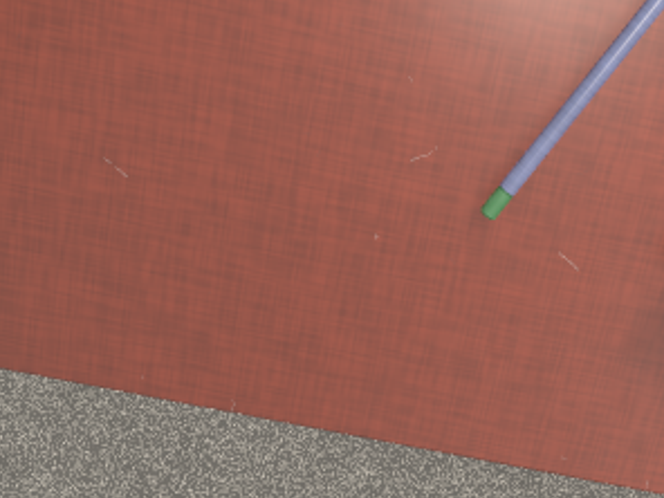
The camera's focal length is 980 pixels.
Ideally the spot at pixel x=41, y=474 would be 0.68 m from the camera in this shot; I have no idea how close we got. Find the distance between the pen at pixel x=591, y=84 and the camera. 0.383 m
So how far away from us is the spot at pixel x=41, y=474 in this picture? 1.574 m
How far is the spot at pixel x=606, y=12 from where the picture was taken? 0.381 m
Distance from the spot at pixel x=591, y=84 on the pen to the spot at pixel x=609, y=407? 0.149 m
